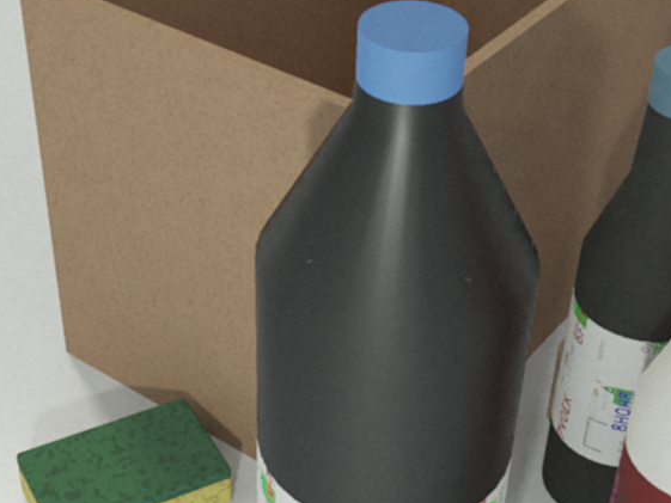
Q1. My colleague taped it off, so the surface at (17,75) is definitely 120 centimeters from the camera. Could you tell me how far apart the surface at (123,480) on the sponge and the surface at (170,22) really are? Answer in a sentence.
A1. The straight-line distance between the surface at (123,480) on the sponge and the surface at (170,22) is 29 centimeters.

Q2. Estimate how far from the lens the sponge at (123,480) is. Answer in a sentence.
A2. In camera coordinates, the sponge at (123,480) has a depth of 77.4 centimeters.

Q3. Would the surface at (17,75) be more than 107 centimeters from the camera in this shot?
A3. Yes.

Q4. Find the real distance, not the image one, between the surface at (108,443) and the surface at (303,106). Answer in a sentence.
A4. Between the surface at (108,443) and the surface at (303,106), the distance is 26.1 centimeters.

